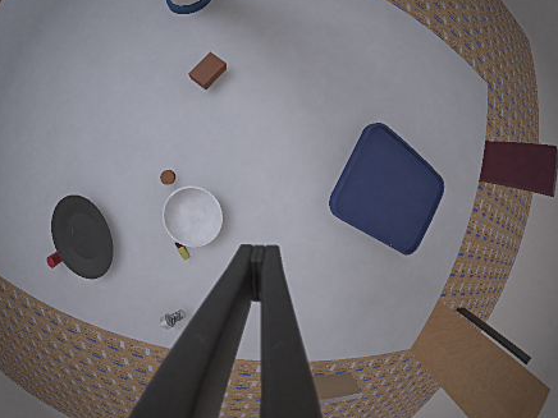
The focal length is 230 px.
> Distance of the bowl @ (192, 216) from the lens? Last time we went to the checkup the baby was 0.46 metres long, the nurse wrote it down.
approx. 0.373 metres
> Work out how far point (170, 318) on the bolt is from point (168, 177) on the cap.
approx. 0.282 metres
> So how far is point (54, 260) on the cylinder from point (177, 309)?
approx. 0.304 metres
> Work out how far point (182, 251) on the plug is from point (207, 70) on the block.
approx. 0.312 metres
